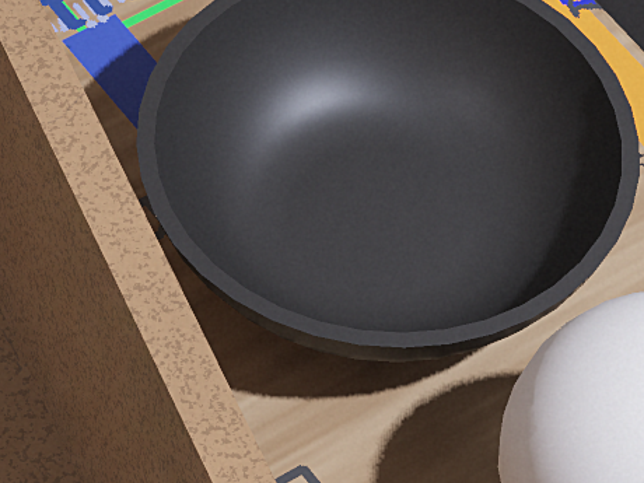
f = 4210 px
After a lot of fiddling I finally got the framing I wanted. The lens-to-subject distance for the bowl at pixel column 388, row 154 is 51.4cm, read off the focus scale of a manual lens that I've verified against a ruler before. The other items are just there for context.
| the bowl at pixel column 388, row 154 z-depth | 51.4cm. |
